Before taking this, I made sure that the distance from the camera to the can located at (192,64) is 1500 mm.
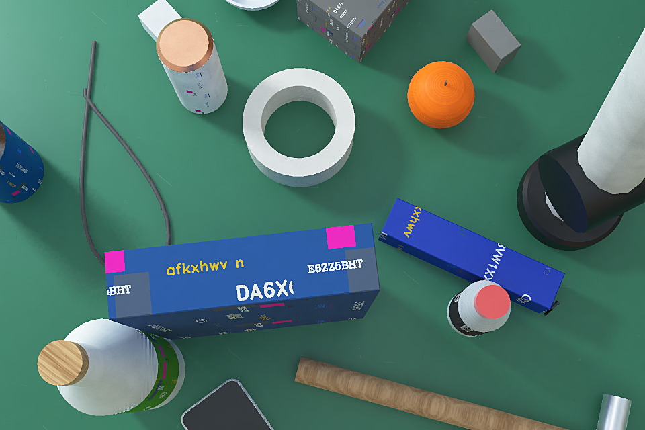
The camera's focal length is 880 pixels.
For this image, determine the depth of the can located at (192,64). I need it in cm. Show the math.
Depth = 150.0 cm (from the question)
Answer: 150.0 cm
